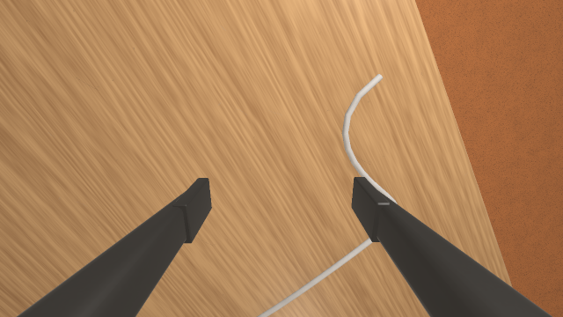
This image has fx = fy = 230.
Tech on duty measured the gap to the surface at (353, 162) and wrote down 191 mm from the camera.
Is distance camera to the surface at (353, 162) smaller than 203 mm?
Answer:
yes
